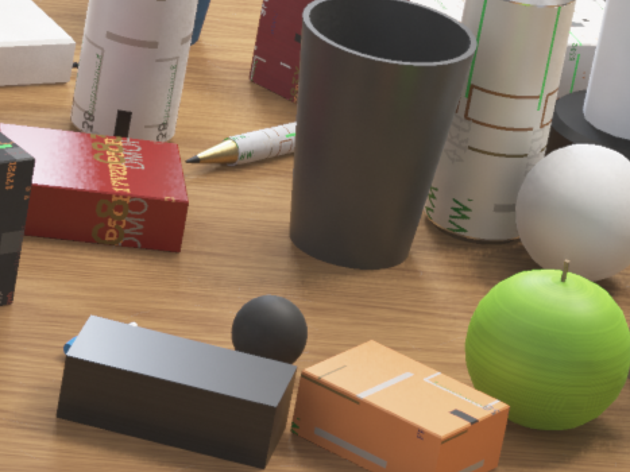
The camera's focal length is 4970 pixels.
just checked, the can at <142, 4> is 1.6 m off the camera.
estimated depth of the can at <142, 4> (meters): 1.6
